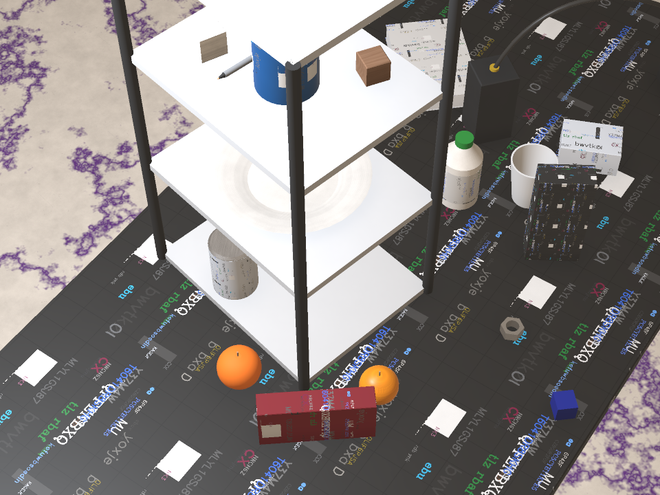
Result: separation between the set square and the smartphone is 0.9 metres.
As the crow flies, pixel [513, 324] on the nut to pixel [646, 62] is 0.7 metres.
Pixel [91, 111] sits 3.3 metres from the camera.
